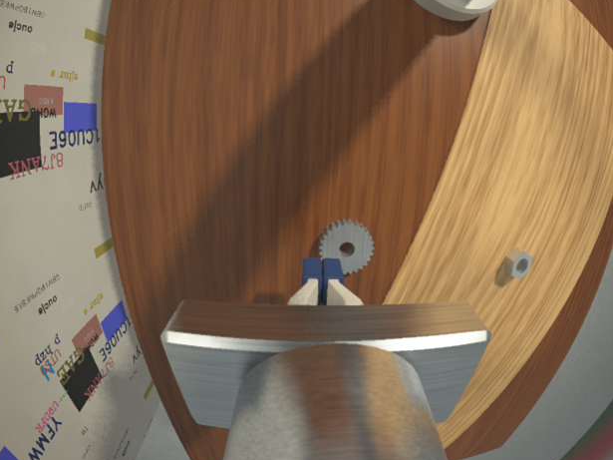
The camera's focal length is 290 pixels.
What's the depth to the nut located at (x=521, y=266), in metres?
0.23 m
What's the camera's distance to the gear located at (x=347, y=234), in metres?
0.214 m
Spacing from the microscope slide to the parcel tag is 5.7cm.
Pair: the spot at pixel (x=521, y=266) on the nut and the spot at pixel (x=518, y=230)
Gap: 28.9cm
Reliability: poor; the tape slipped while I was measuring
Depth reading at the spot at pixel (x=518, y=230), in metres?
0.225 m
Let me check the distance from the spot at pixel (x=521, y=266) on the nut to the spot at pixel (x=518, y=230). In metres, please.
0.038 m
